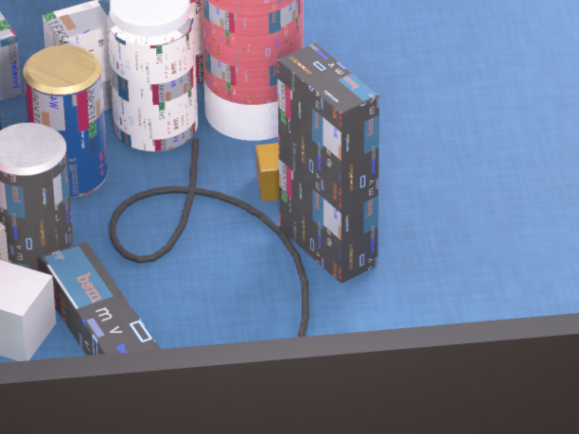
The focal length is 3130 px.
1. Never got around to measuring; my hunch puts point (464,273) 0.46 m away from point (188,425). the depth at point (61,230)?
About 2.59 m.
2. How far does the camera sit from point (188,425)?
About 2.1 m.
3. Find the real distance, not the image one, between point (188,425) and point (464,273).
About 0.56 m.
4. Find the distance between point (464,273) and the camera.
About 2.61 m.
